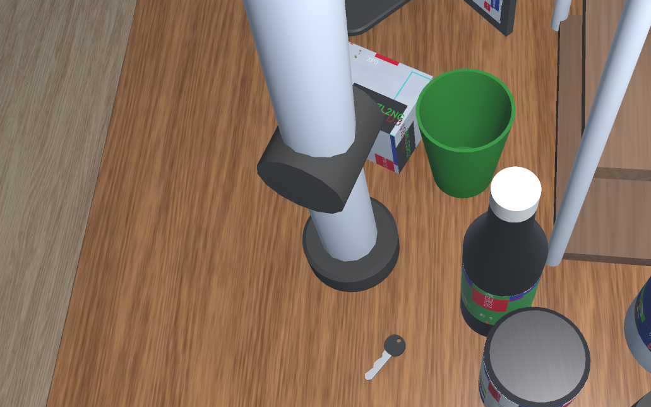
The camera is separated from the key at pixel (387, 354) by 64 centimeters.
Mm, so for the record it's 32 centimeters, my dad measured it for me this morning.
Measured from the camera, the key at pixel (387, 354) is 32 centimeters away.
